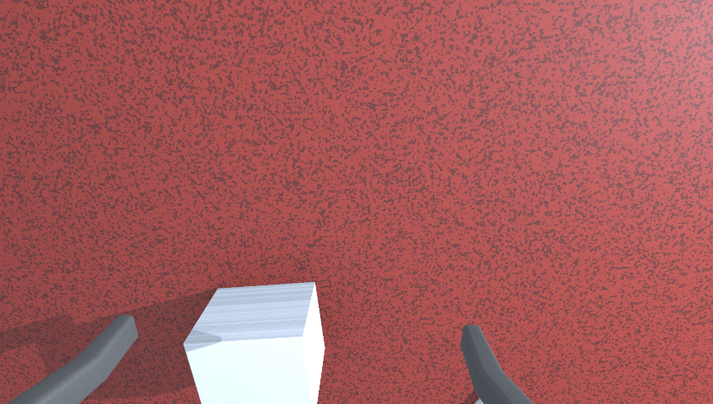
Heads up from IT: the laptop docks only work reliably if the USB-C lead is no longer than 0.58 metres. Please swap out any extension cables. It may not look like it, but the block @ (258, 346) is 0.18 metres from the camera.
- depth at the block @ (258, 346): 0.18 metres.
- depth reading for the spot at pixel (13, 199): 0.21 metres.
